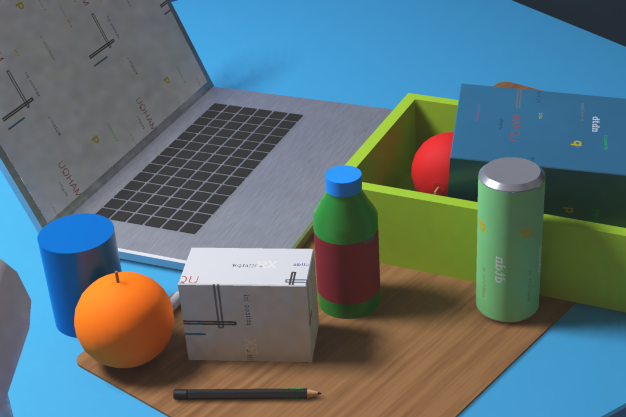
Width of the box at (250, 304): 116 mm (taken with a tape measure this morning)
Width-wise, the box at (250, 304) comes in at 116 mm.
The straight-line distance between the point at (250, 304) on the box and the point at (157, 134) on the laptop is 435 mm.
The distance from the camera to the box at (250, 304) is 948 mm.
